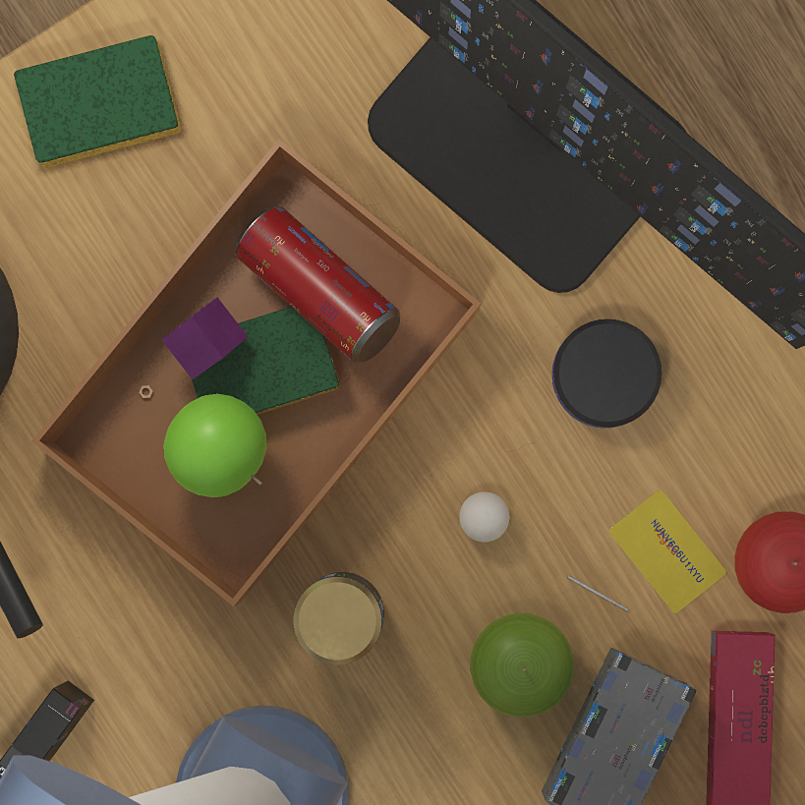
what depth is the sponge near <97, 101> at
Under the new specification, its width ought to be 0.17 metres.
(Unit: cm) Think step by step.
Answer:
True size ~ 8.0 cm
Opposite edges: (84, 52), (110, 151)
Apparent size = sqrt((110 - 84)**2 + (151 - 52)**2) = 102 px
Focal length ~ 2330 px
Distance = focal length * true size / apparent size = 2330 * 8.0 / 102 = 182.7 cm
